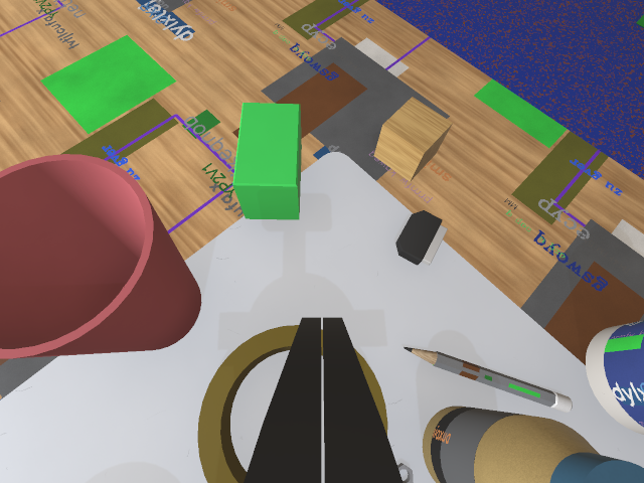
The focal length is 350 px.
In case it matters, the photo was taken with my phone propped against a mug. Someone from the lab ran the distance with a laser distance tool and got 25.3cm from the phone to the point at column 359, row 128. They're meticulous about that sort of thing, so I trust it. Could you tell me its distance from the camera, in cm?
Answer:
25.3
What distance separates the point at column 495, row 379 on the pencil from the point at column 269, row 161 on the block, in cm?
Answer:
16.6
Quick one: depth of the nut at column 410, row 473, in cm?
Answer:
16.6
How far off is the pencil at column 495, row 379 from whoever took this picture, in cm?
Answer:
18.1
